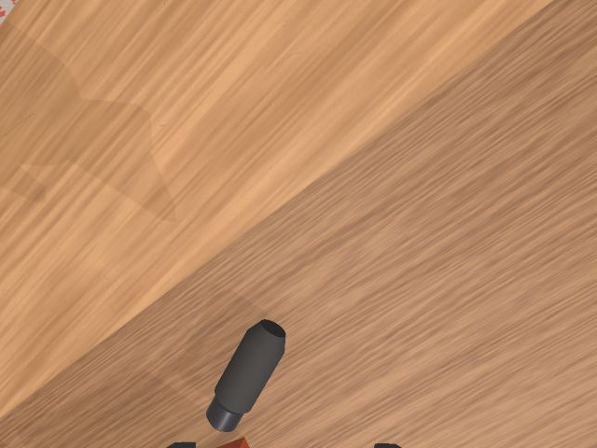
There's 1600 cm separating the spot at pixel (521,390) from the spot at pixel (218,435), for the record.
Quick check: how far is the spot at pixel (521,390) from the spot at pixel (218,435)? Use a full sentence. It looks closer to 13.3 cm, so I'd double-check that 1600 cm.
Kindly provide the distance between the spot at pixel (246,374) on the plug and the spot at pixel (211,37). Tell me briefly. Around 14.2 cm, point to point.
